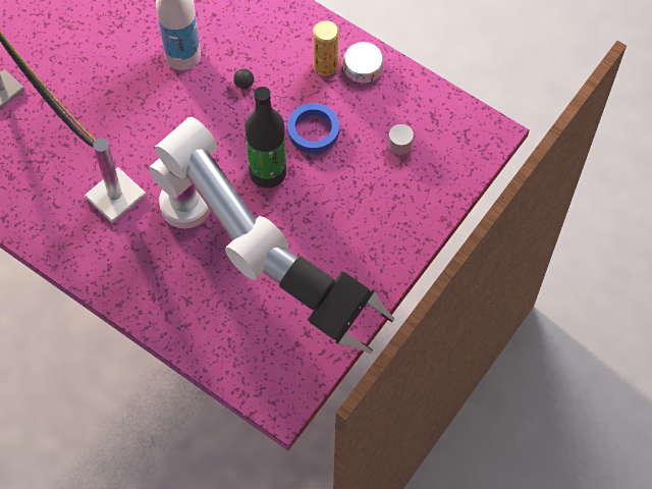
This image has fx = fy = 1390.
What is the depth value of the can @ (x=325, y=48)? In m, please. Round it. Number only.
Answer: 2.8
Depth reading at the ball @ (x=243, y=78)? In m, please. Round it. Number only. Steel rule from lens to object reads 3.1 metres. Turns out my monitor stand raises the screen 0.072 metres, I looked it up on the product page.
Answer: 3.1
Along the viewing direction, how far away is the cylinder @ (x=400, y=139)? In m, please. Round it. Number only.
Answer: 3
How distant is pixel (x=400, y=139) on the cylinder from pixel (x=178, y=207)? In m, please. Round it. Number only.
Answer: 0.5
